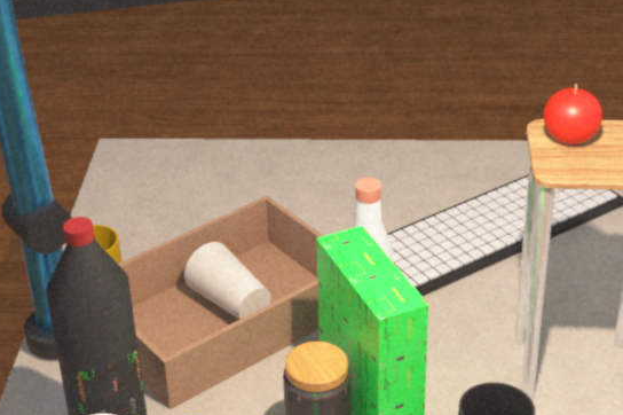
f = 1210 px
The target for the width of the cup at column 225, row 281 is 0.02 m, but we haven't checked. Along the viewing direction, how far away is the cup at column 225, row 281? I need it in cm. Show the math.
Real size ≈ 6.1 cm
Opposite edges: (209, 299), (243, 266)
Size in the image = √((243 − 209)² + (299 − 266)²) = 47 px
Distance from the camera = focal length × real size / size in the image = 1210 × 6.1 / 47 = 157.0 cm
